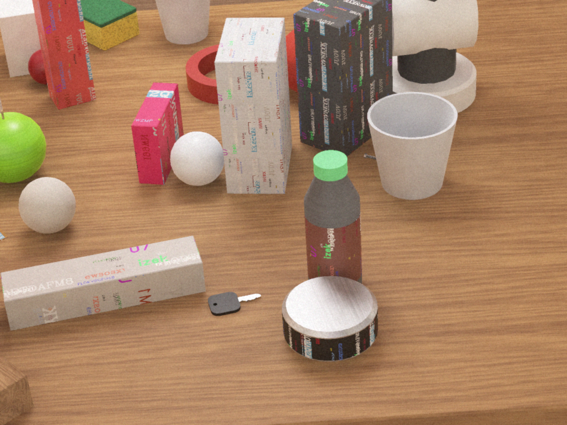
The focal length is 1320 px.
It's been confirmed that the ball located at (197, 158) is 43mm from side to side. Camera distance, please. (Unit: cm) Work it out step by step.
True size = 4.3 cm (given)
Endpoints: (170, 158), (223, 158)
Apparent size = 223 − 170 = 53 px
Depth = focal length × true size / apparent size = 1320 × 4.3 / 53 = 107.1 cm
